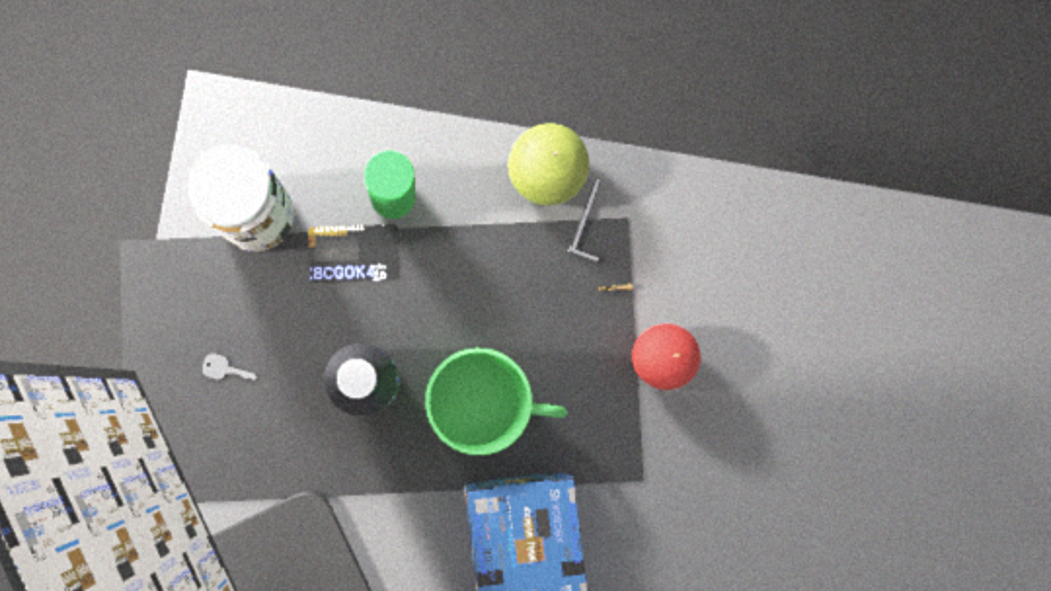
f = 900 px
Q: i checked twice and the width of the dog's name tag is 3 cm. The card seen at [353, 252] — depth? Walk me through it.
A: True size ≈ 5.1 cm
Edges: (352, 227), (354, 280)
Size in pixels = sqrt((354 - 352)^2 + (280 - 227)^2) = 53 px
Depth = focal length * true size / size in pixels = 900 * 5.1 / 53 = 86.6 cm
